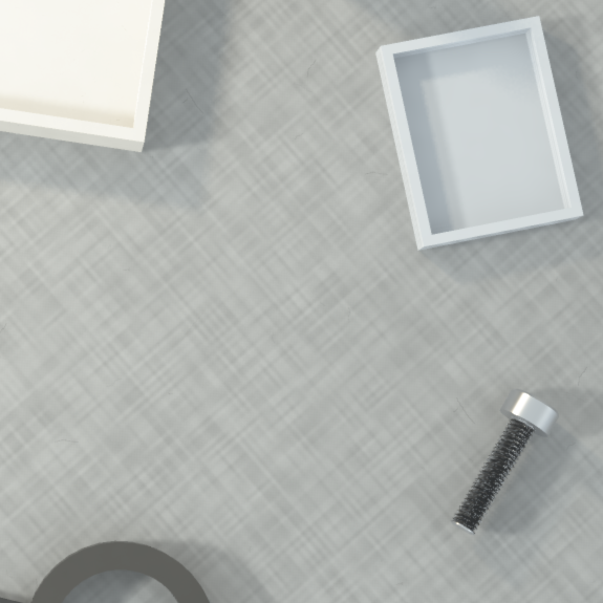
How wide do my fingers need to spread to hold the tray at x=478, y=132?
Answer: I'd say 9.7 cm.
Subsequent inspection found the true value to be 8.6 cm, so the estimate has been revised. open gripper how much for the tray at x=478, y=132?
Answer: Using the given value, 8.6 cm.
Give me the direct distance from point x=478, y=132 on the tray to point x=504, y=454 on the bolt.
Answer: Straight line: 16.6 cm.
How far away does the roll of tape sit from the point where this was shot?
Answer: 90.1 cm from the camera.
